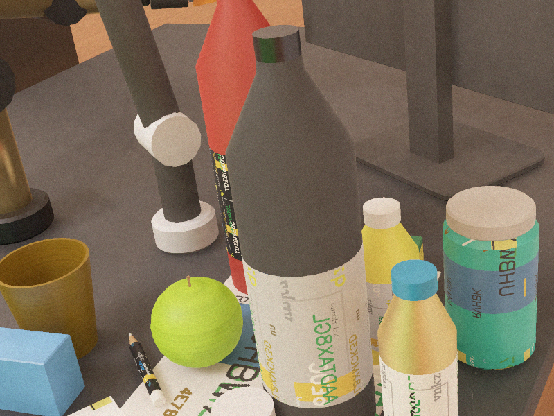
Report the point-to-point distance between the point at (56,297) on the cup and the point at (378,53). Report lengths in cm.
Roughly 57.9 cm
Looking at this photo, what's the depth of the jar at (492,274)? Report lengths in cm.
Roughly 61.8 cm
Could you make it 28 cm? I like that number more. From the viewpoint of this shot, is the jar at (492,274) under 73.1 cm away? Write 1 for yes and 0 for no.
1
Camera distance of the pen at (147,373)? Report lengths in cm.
Roughly 69.7 cm
